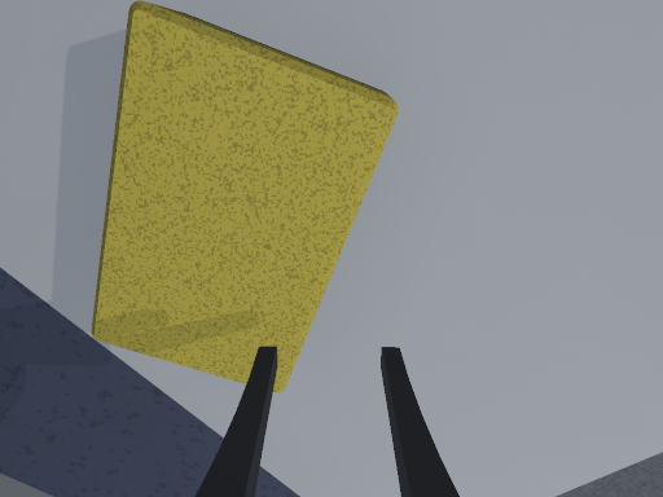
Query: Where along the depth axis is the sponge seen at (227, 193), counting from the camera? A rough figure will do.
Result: Approx. 11 centimeters
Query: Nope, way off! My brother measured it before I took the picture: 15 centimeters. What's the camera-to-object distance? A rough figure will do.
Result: 15 centimeters
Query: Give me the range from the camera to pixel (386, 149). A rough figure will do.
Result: Approx. 18 centimeters
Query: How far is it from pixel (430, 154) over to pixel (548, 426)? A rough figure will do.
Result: Approx. 19 centimeters
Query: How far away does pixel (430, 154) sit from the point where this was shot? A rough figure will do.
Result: Approx. 18 centimeters
